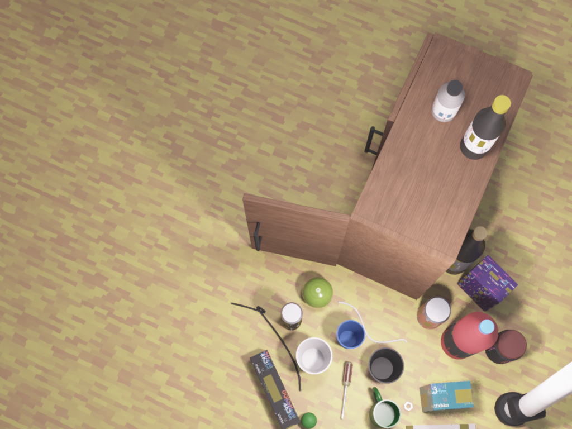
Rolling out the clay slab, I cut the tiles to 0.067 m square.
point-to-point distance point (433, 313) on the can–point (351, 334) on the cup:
0.23 m
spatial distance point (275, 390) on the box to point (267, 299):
0.24 m
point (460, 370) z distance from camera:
2.02 m
